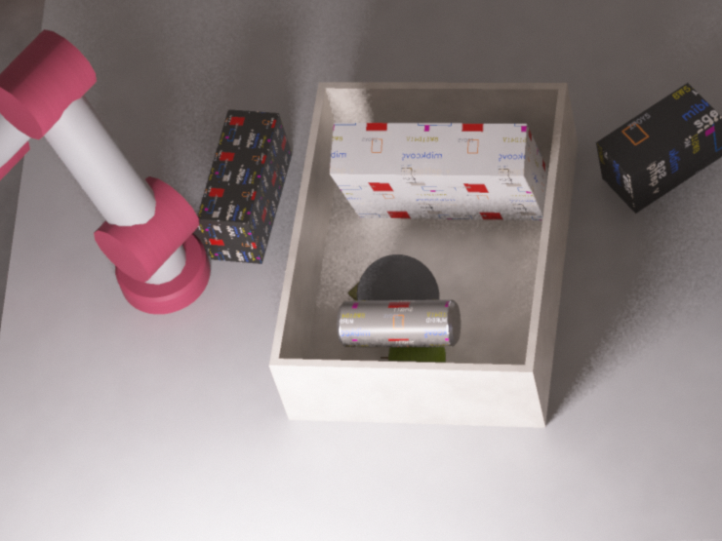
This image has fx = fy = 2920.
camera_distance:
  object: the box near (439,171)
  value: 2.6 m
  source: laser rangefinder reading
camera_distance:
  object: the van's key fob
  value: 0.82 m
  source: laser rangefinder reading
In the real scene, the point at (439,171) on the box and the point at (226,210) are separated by 0.2 m, point to point.
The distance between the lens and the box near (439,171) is 2.6 m.
